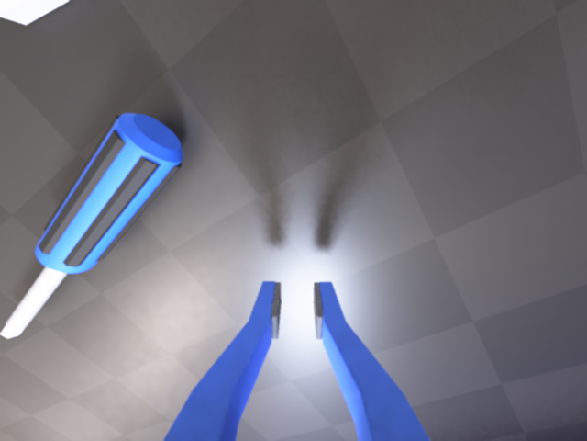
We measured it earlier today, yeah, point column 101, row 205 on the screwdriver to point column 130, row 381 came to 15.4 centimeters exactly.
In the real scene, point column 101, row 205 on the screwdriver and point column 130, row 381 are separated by 15.4 centimeters, point to point.
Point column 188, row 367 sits 15.7 centimeters from the camera.
